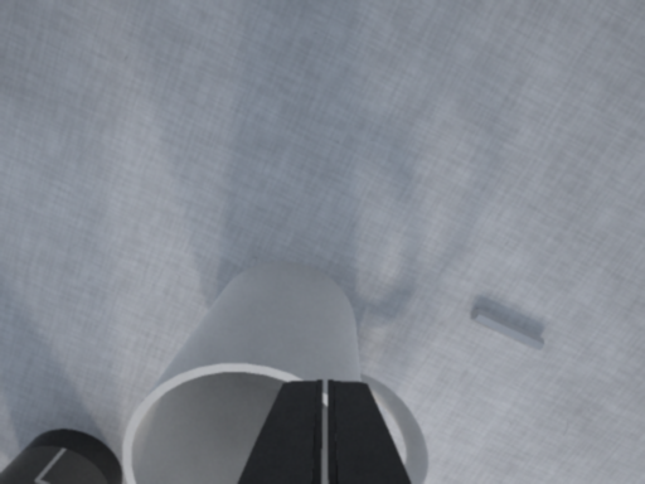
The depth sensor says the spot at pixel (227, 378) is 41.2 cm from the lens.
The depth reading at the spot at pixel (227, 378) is 41.2 cm.
